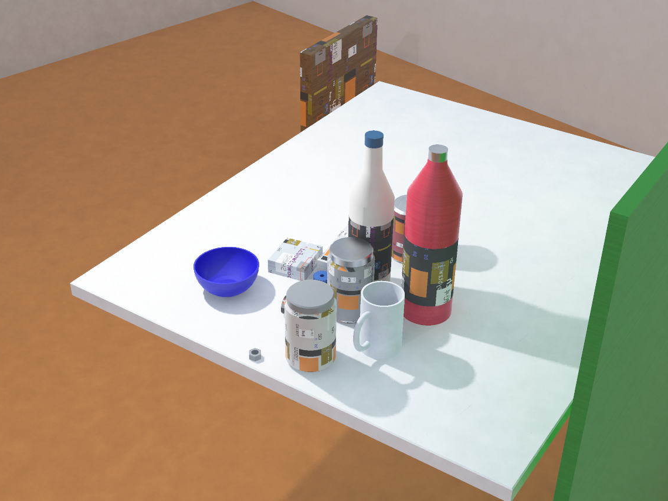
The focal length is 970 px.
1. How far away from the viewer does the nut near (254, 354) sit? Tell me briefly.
Roughly 5.2 feet.
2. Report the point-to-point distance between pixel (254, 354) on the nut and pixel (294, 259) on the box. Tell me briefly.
~0.8 feet
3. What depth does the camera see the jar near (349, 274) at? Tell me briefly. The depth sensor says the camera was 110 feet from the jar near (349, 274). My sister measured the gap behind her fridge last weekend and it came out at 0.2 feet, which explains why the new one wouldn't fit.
110 feet can't be right. It looks like about 5.2 feet.
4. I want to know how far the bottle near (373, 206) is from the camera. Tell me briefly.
Roughly 5.2 feet.
